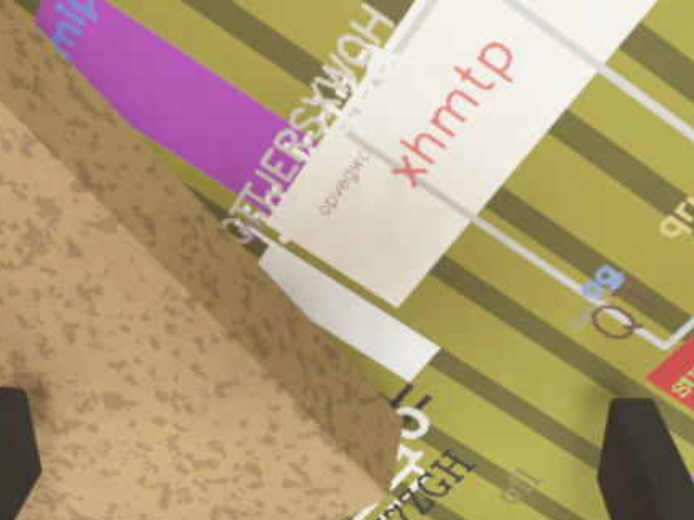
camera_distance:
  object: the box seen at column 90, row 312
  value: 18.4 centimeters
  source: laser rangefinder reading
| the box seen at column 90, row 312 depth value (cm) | 18.4 |
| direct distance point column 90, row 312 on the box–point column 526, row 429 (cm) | 11.7 |
